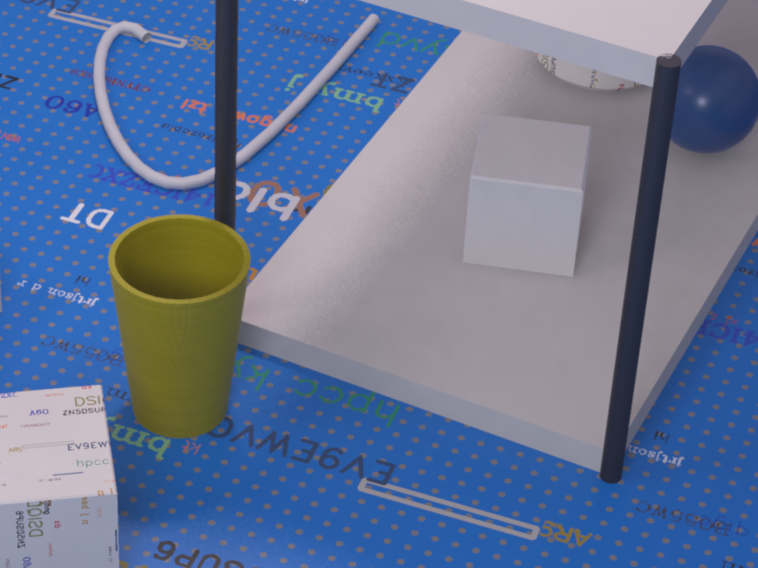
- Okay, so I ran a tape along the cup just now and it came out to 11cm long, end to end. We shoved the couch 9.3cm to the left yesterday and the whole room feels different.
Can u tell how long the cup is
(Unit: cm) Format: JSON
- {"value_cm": 11}
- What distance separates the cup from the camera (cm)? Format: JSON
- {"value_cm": 119.3}
